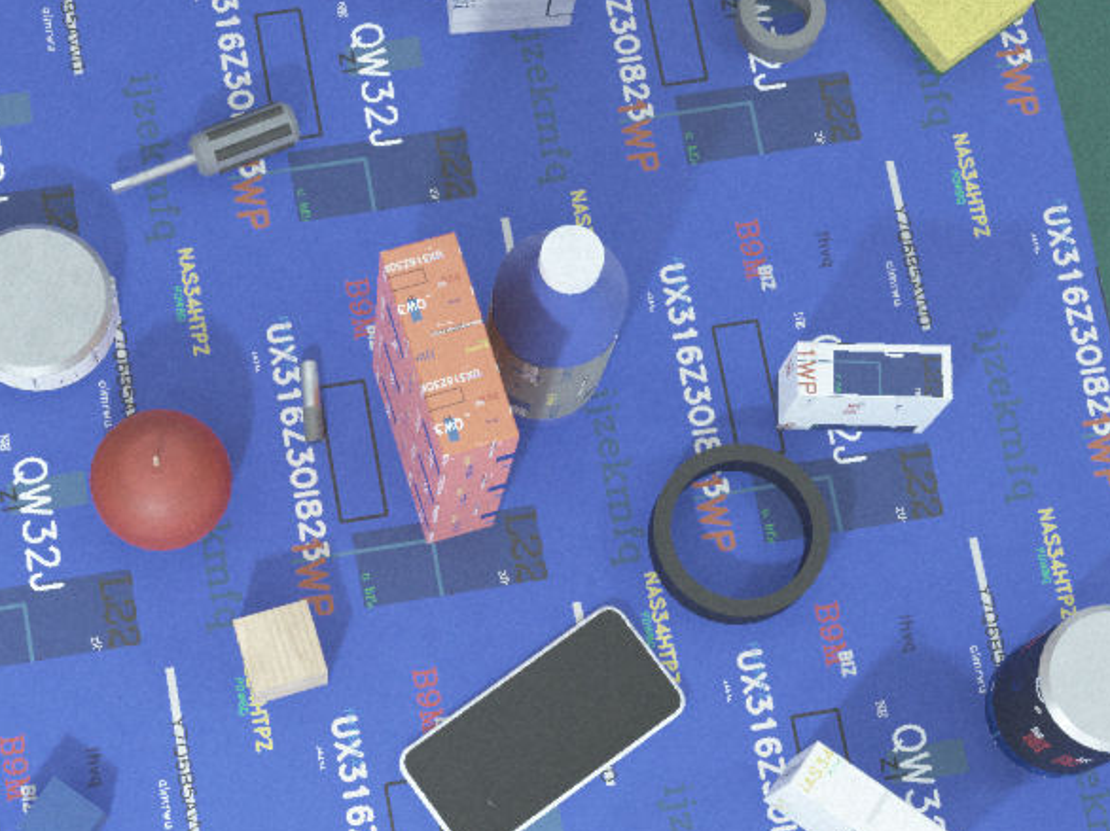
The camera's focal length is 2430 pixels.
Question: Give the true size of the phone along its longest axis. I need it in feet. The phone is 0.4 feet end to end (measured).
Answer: 0.4

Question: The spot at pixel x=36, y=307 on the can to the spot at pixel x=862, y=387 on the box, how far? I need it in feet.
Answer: 1.2

